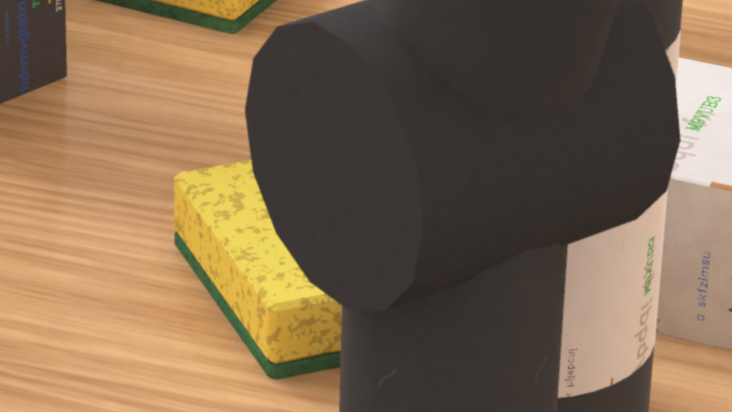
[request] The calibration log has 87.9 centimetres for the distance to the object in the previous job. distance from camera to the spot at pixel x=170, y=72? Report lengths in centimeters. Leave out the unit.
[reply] 130.5
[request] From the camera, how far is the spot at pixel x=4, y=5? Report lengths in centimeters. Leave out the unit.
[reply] 125.8
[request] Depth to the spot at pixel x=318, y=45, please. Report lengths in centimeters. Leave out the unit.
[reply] 84.6
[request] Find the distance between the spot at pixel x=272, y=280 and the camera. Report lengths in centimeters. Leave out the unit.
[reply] 110.3
